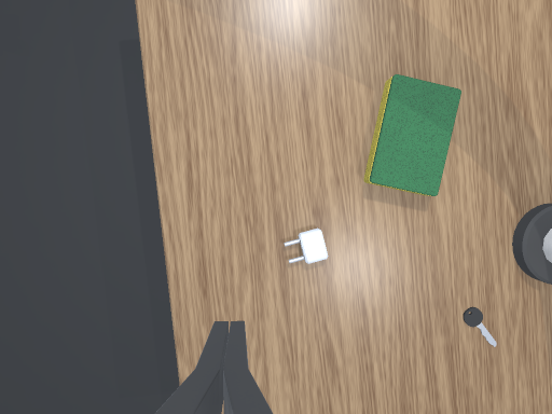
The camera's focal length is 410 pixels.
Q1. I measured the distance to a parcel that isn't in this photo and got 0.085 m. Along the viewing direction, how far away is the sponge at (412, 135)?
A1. The distance from the camera to the sponge at (412, 135) is 0.421 m.

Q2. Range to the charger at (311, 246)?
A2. Along the camera's viewing axis, the charger at (311, 246) is 0.432 m out.

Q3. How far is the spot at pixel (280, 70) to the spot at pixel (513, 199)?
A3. Measured in 3D, the distance from the spot at pixel (280, 70) to the spot at pixel (513, 199) is 0.296 m.

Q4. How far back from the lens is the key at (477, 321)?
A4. Relative to the camera, the key at (477, 321) sits at a depth of 0.465 m.

